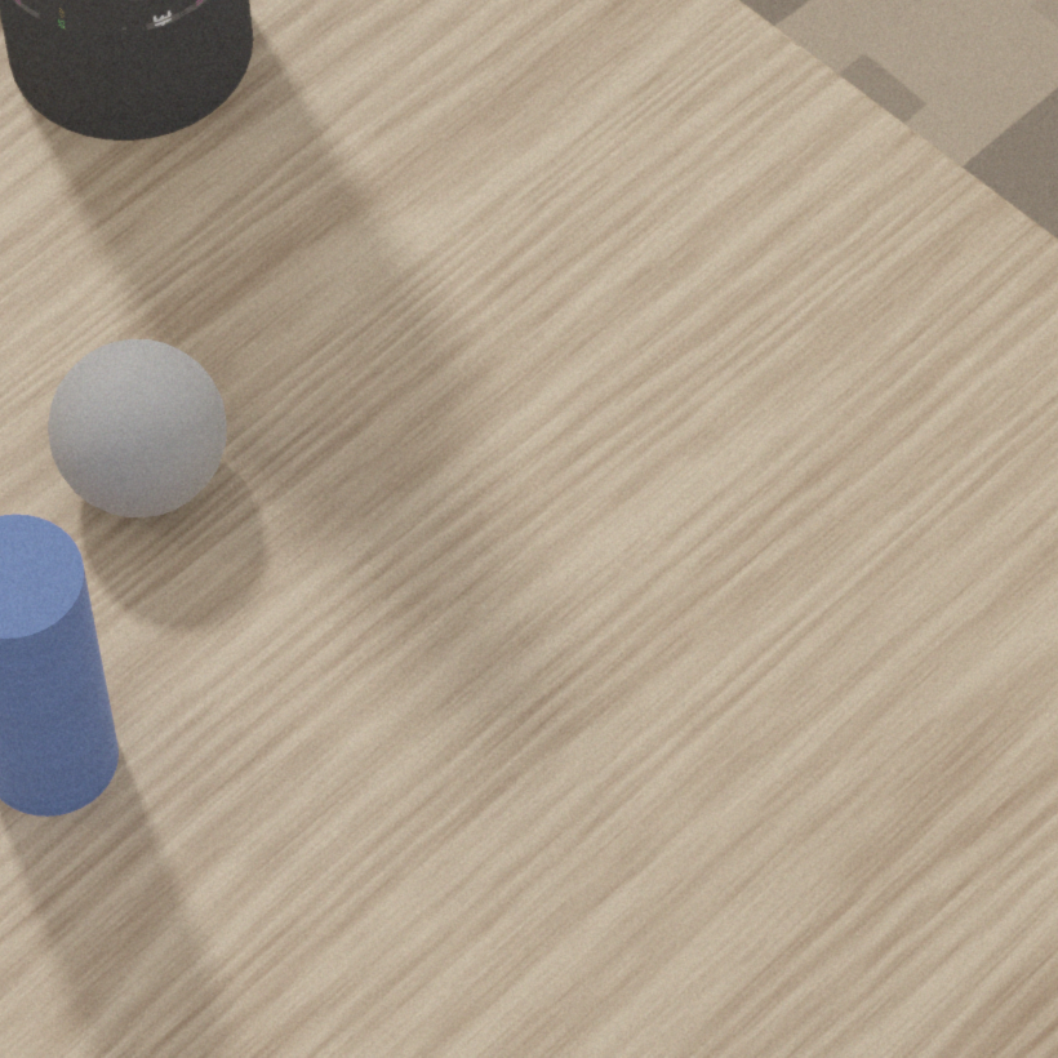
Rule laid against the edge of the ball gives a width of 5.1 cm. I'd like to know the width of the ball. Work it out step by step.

True span: about 5.1 cm, as given
There's nothing to calculate: the width is 5.1 cm.
